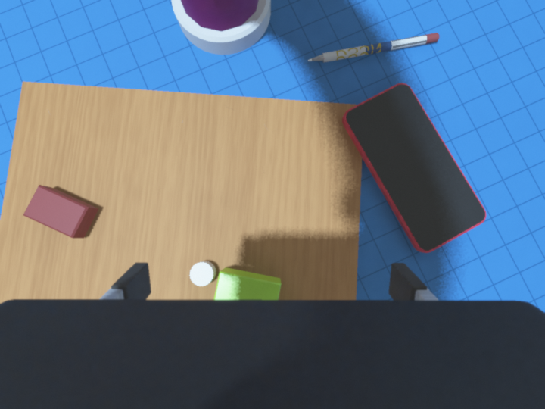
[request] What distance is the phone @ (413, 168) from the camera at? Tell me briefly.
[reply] It's roughly 27 centimetres from the lens.
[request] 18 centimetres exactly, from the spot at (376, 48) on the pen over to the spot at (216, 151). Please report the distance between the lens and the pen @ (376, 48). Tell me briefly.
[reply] 29 centimetres.
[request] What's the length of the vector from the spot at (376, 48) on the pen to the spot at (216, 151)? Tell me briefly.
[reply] That's given as 18 centimetres.
